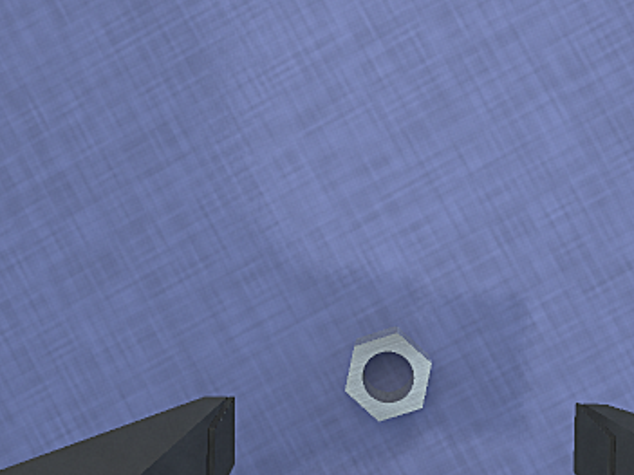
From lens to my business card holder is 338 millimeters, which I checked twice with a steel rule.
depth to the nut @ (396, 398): 222 millimeters.
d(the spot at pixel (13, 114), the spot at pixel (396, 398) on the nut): 166 millimeters.
